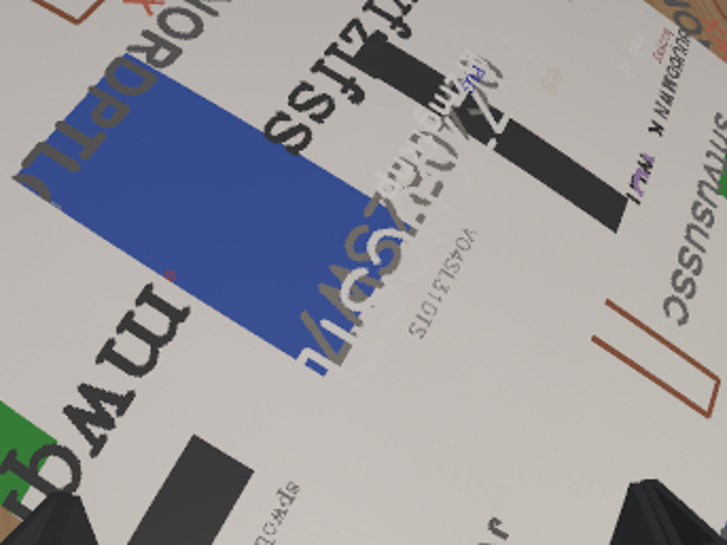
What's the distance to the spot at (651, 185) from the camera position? approx. 17.2 cm
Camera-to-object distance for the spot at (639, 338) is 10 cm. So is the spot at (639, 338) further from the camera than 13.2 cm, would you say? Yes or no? no
